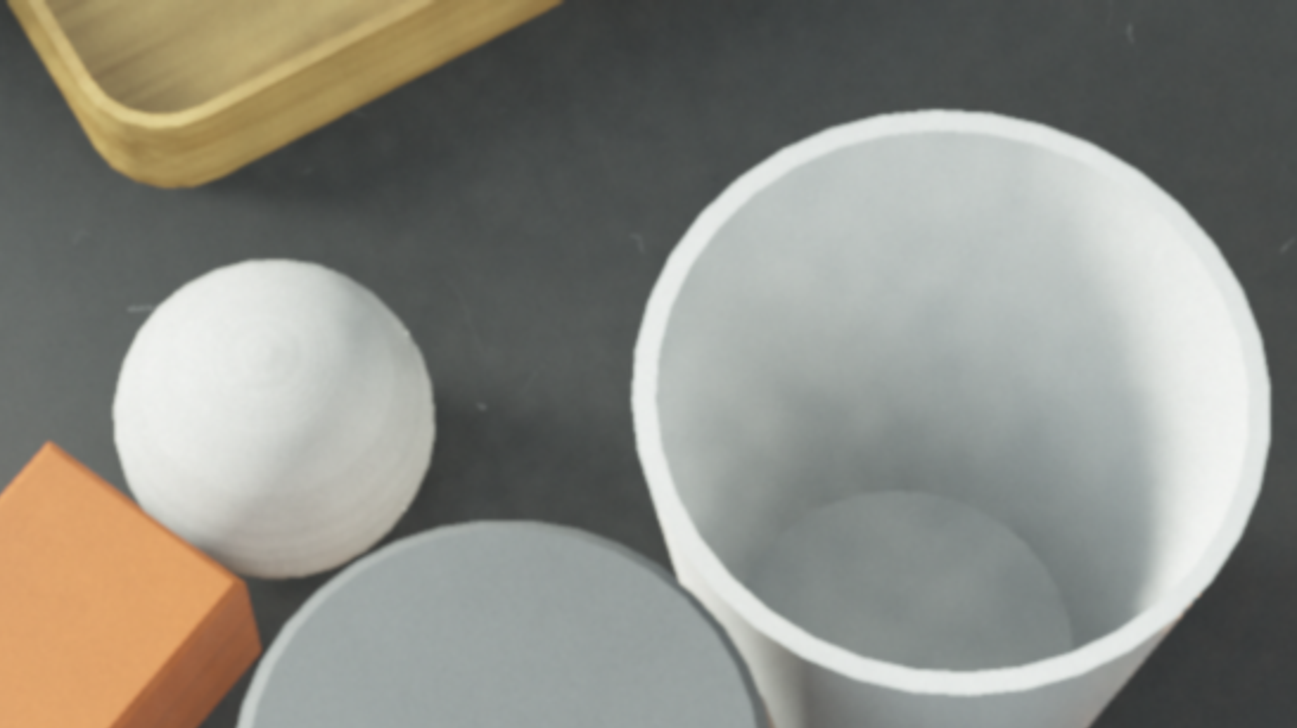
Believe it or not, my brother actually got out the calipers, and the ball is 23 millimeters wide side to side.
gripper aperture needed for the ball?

23 millimeters

